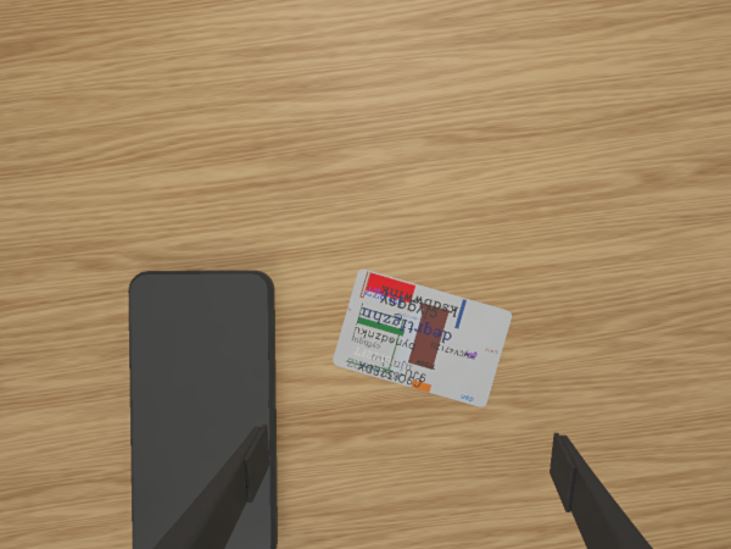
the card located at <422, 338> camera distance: 26 centimeters
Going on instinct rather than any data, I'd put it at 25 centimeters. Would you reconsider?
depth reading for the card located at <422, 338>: 26 centimeters
